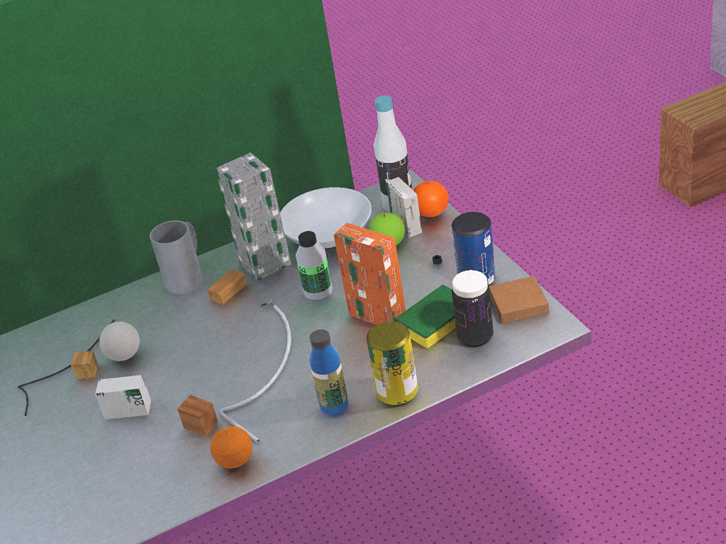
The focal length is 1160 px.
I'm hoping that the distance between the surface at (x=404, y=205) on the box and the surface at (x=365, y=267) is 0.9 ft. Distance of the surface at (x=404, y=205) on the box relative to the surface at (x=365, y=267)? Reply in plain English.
Straight-line distance, the surface at (x=404, y=205) on the box to the surface at (x=365, y=267): 0.8 ft.
